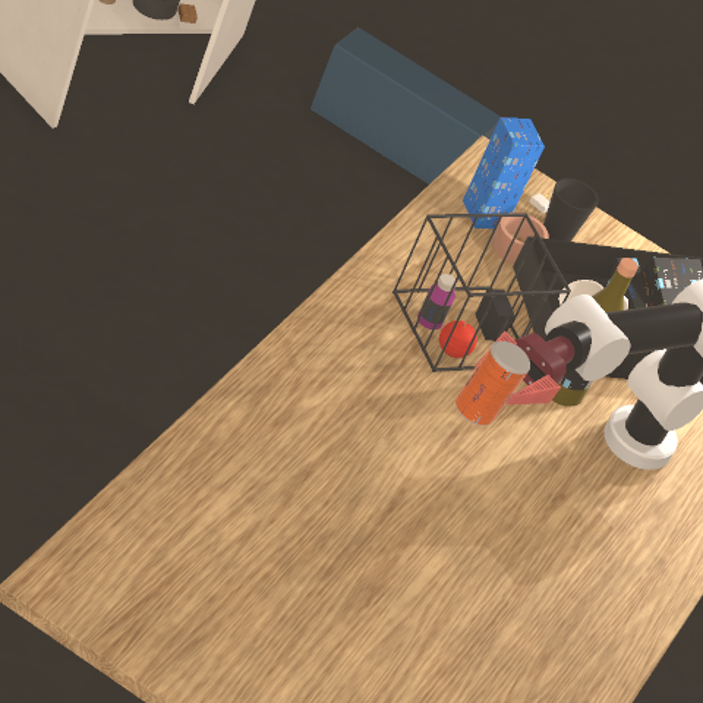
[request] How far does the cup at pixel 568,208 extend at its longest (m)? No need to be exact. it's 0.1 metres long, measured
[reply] 0.1 metres
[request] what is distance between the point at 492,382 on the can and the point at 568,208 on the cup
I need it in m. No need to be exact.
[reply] 0.7 metres
